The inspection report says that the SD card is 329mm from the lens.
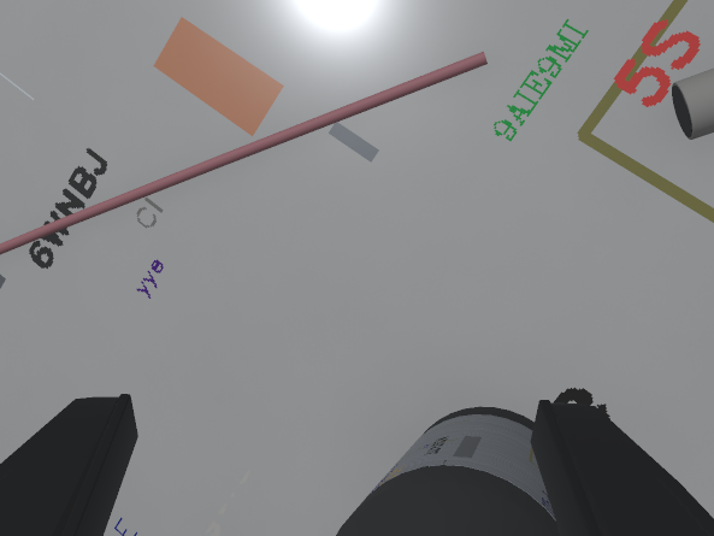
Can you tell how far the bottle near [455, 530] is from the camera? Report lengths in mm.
Its depth is about 140mm.
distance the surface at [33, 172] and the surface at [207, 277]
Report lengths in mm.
Roughly 96mm.
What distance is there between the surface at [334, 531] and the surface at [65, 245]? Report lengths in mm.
About 162mm, straight-line.
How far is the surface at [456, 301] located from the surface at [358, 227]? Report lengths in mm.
Straight line: 45mm.
